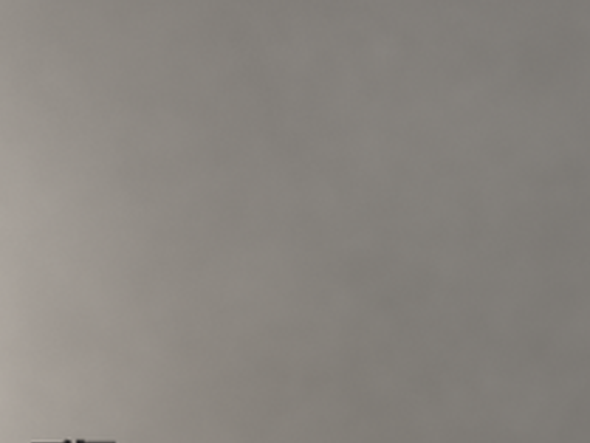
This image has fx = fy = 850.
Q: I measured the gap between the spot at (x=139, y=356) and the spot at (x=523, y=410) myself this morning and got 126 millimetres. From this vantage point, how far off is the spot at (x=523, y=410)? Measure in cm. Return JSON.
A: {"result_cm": 29.5}
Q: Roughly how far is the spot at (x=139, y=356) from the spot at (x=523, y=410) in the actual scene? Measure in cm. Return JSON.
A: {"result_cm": 12.6}
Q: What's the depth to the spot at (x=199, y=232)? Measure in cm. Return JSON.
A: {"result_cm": 25.3}
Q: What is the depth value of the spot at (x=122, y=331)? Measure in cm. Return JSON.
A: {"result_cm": 25.6}
